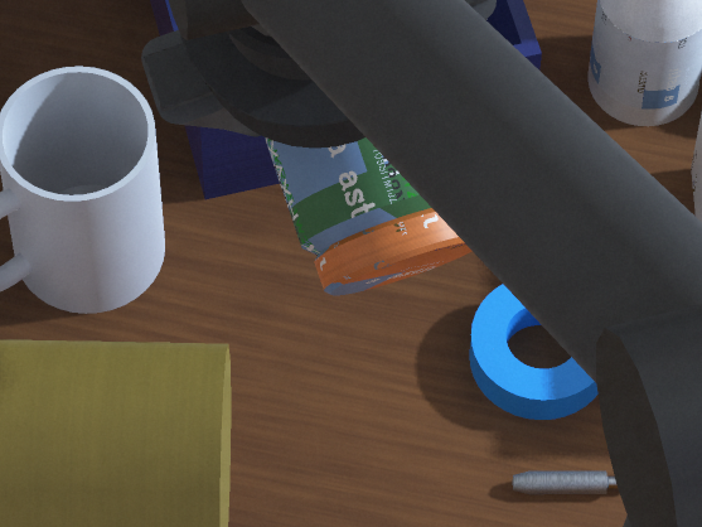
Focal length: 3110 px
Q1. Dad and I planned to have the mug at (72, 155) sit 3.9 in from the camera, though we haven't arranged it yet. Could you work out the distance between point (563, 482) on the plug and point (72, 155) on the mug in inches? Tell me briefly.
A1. Around 10.4 in, point to point.

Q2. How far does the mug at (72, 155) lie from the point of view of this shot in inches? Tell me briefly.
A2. Maybe 55 in.

